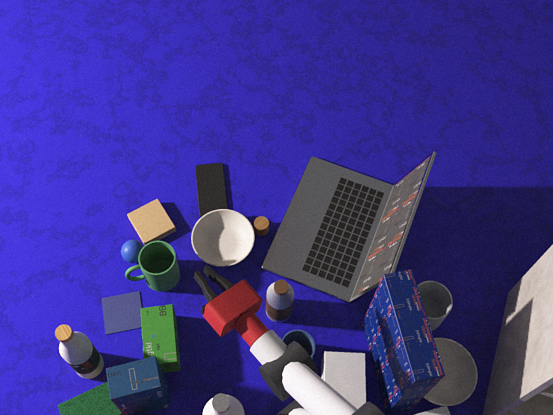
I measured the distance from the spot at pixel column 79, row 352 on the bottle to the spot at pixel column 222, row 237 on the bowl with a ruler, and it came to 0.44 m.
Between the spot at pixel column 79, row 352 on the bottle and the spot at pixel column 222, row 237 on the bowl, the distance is 0.44 m.
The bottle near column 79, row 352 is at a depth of 1.35 m.
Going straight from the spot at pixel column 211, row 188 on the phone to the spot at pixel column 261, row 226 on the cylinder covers 0.17 m.
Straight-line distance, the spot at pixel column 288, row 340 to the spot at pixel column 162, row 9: 1.02 m.
